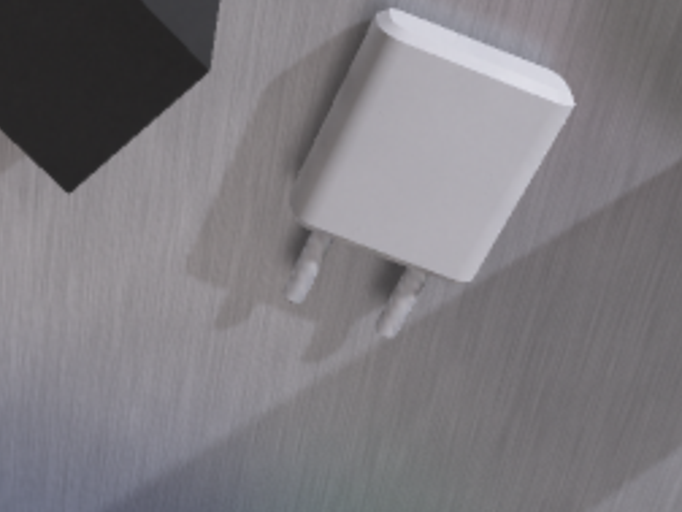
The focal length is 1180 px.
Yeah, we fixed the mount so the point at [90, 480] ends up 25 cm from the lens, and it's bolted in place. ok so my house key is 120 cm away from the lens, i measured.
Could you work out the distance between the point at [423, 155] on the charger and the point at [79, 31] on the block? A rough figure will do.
~7 cm

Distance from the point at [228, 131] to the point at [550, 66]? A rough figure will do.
~6 cm

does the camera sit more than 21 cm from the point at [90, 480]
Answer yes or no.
yes

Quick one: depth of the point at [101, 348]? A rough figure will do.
~23 cm

